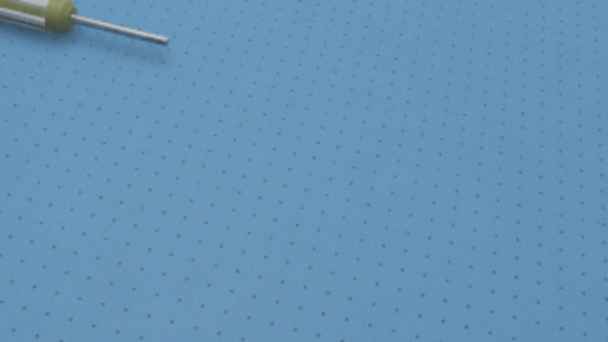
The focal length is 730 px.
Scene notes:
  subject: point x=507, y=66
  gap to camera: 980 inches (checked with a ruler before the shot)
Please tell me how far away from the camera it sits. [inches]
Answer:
Roughly 15 inches. The 980 inches figure must have the wrong number or unit.
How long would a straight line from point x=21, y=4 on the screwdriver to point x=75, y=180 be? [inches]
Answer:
4 inches
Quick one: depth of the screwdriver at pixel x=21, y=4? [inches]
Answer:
13.8 inches
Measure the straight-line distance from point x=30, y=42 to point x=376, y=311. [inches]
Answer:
8.4 inches
